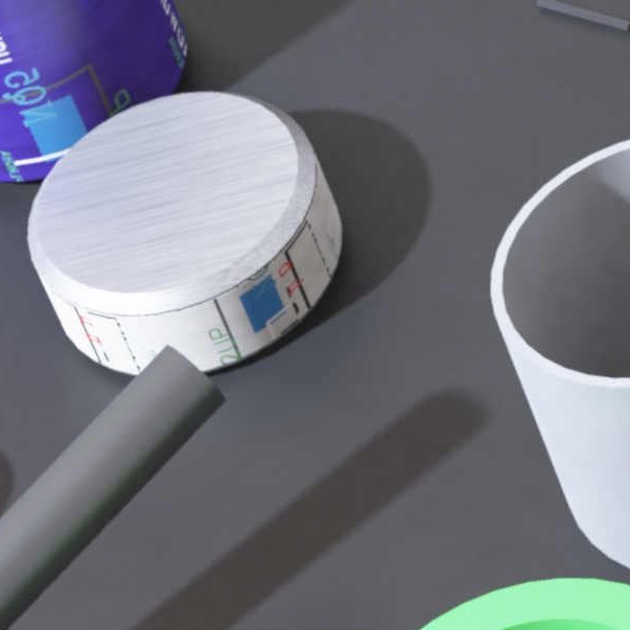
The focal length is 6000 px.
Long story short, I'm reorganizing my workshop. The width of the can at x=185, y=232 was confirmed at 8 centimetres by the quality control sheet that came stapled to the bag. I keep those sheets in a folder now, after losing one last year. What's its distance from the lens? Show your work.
True size ≈ 8.0 cm (given)
Edges: (50, 296), (321, 171)
Size in pixels = √((321 - 50)² + (296 - 171)²) = 298 px
Distance from the camera = focal length · true size / size in pixels = 6000 · 8.0 / 298 = 161.1 cm
